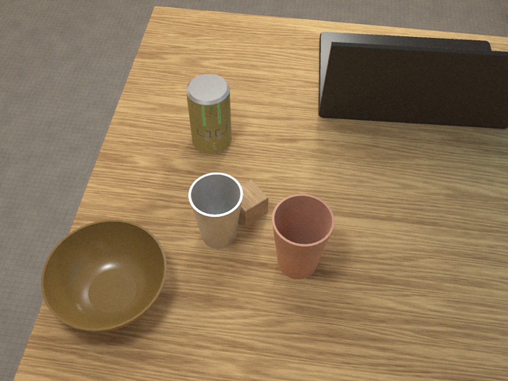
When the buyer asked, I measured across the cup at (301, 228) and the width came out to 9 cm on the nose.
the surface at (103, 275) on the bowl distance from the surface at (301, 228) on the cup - 34 cm
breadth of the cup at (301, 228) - 9 cm
